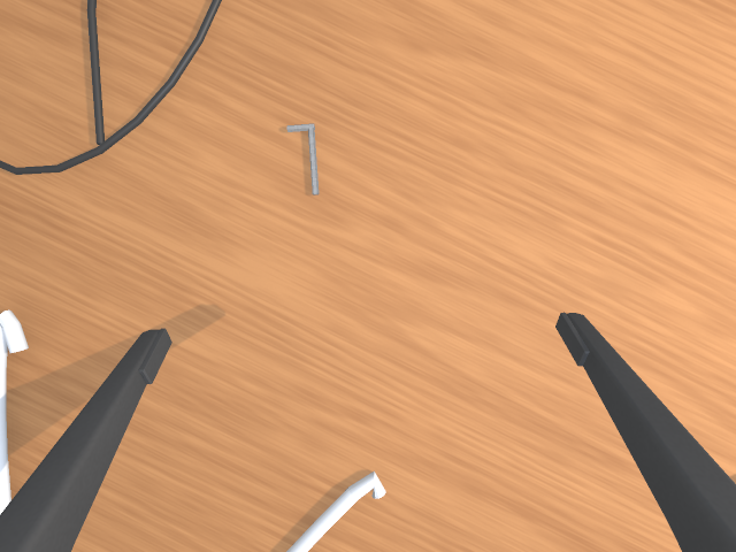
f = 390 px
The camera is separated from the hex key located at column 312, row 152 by 0.179 metres.
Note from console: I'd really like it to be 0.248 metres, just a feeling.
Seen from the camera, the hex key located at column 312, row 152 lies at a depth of 0.179 metres.
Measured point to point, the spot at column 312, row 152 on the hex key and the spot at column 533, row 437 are 0.166 metres apart.
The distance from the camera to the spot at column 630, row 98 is 0.177 metres.
